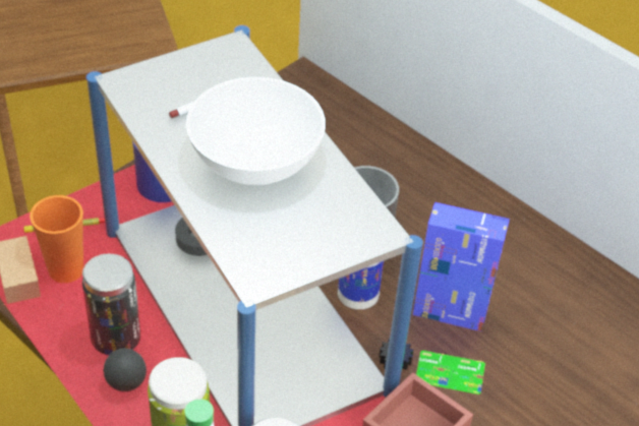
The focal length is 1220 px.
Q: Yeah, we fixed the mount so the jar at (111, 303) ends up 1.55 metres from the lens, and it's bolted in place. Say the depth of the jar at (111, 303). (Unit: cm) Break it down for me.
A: Depth = 155.0 cm (as stated)
Answer: 155.0 cm
